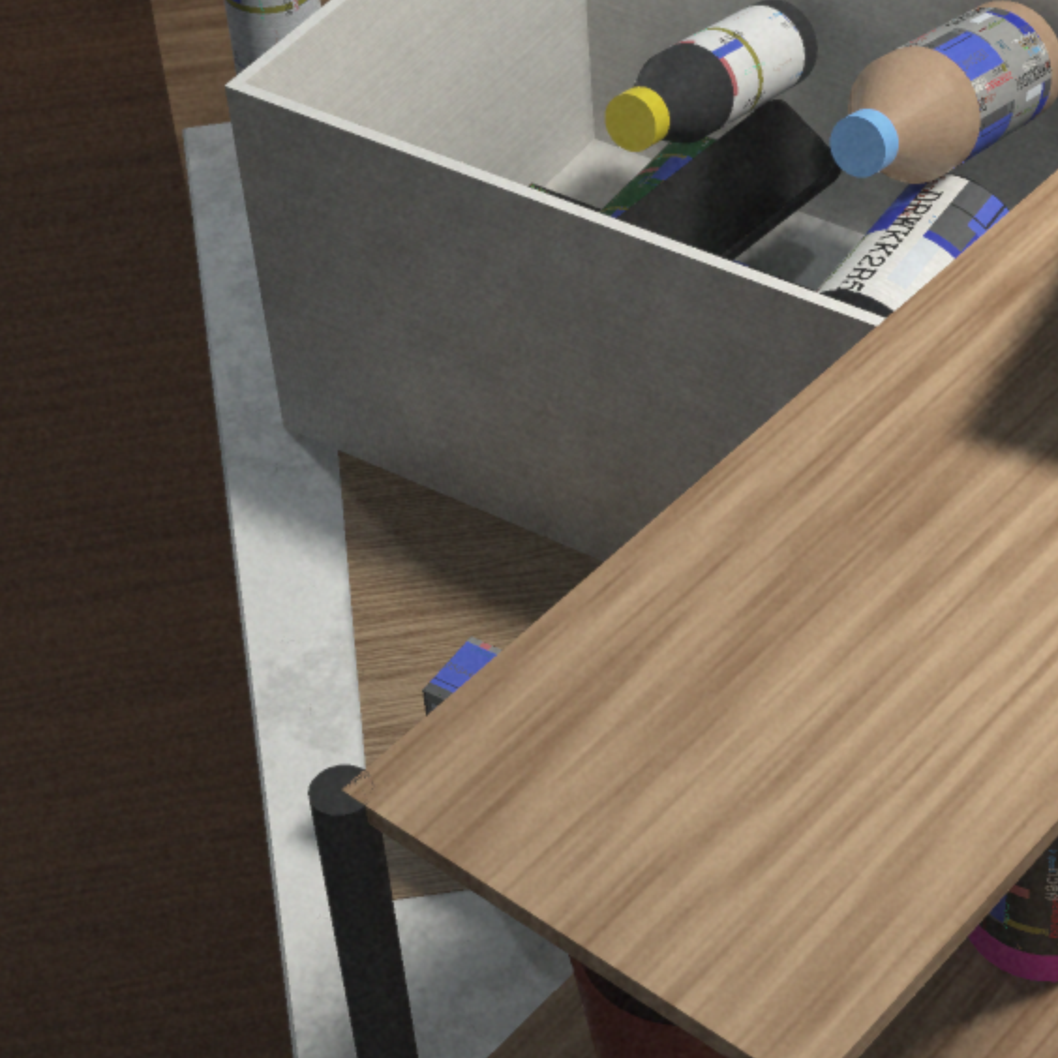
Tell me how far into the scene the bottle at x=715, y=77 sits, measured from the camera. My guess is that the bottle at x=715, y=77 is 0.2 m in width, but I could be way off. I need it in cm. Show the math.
Real span ≈ 4.6 cm
Edge pixels: (689, 39), (731, 120)
Span in the image = √((731 − 689)² + (120 − 39)²) = 91 px
Focal length ≈ 2800 px
Depth = focal length × real span / span in the image = 2800 × 4.6 / 91 = 141.5 cm
